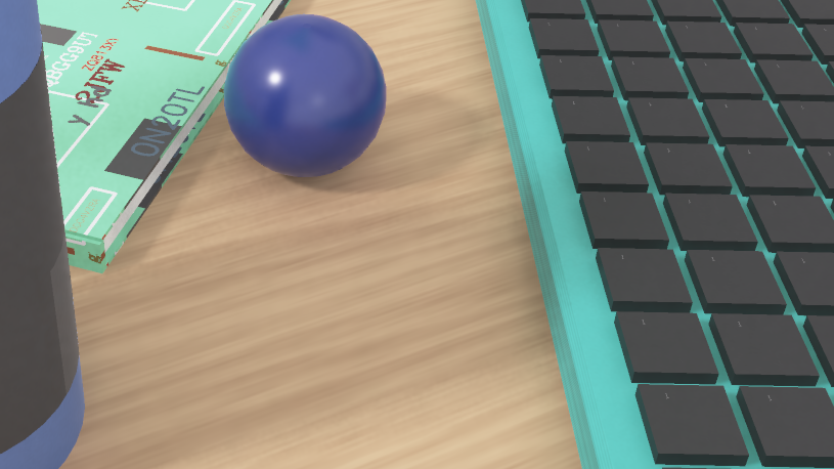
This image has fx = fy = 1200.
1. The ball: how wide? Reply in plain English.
Somewhere near 3.8 centimeters.
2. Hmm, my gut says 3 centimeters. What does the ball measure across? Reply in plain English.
My estimate is 3.8 centimeters.
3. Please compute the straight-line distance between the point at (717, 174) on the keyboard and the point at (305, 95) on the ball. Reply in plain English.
roughly 9.7 centimeters
